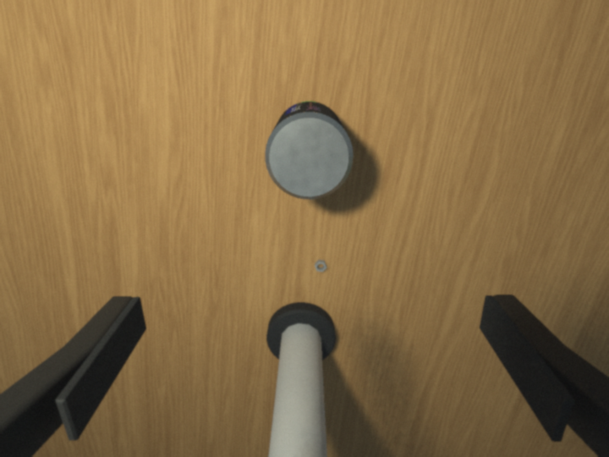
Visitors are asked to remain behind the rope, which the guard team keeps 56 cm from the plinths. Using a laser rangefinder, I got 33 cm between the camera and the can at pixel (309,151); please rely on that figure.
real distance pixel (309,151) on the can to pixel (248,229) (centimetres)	17.7
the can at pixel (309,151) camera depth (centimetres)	33
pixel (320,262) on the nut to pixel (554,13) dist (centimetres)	35.2
